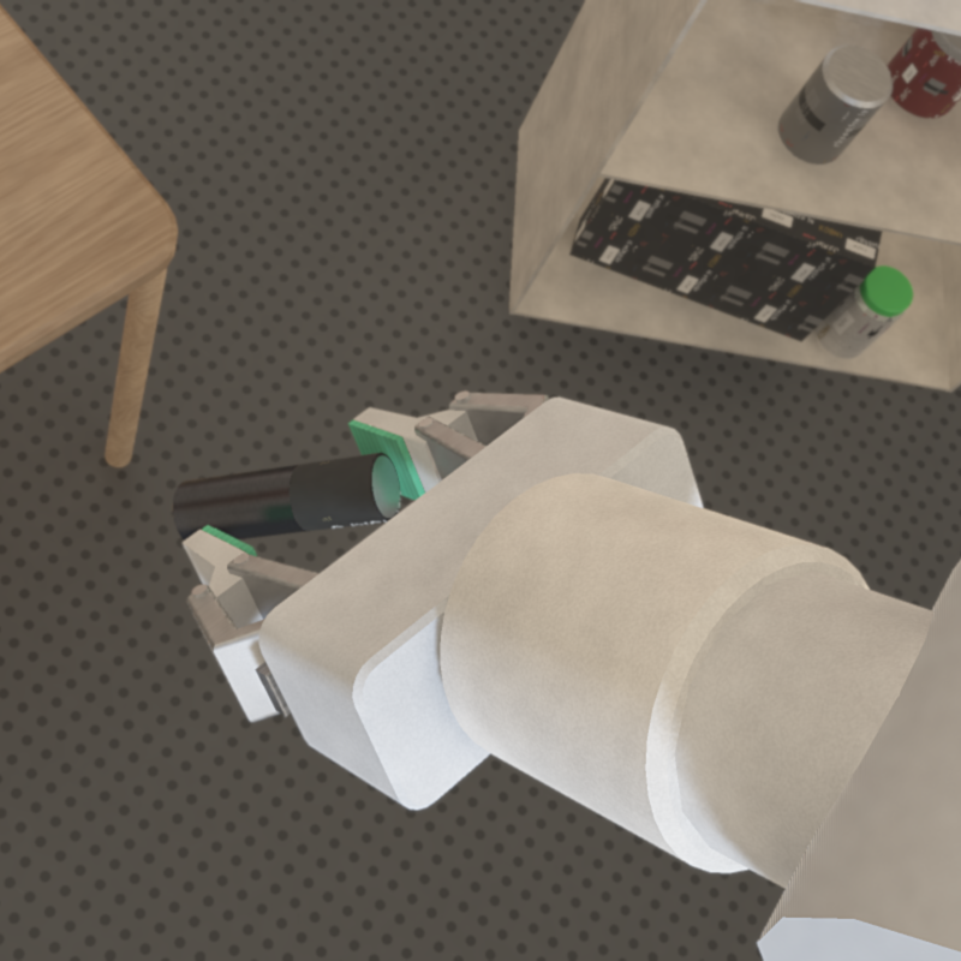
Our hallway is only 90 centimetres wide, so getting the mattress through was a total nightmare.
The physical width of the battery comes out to 2 centimetres.
